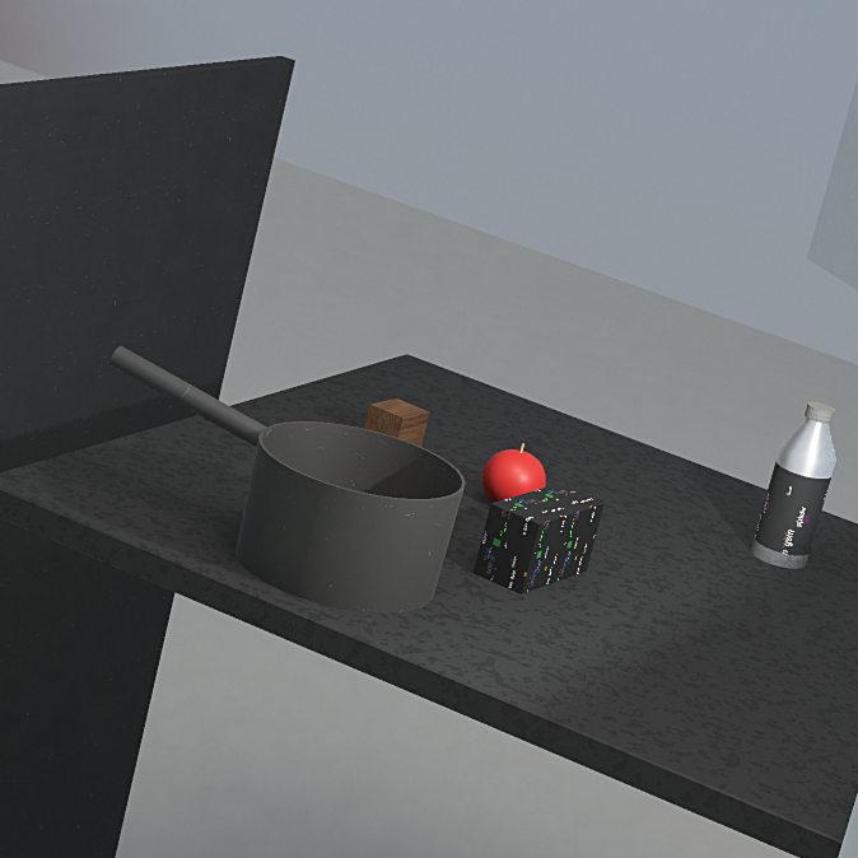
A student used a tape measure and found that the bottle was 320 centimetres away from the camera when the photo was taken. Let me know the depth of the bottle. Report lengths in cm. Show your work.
Depth = 320.0 cm, as given
Answer: 320.0 cm
